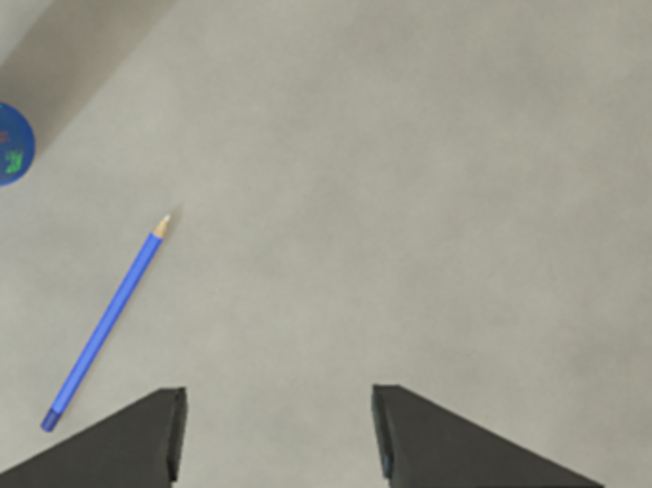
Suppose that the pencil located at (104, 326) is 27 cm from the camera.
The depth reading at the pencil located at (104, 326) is 27 cm.
